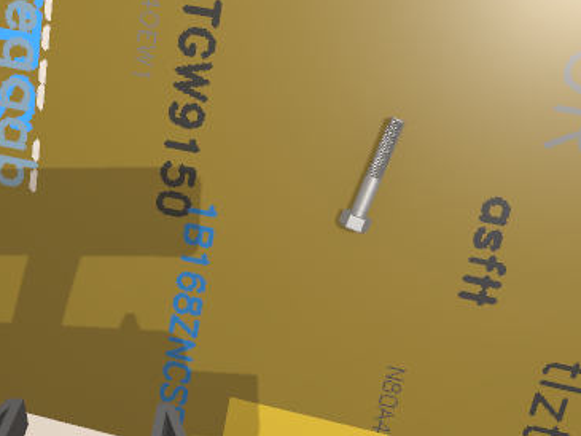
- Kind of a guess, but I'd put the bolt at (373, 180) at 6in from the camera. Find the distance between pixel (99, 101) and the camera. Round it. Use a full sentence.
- The depth of pixel (99, 101) is 8in.
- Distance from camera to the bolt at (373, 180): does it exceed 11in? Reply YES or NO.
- NO
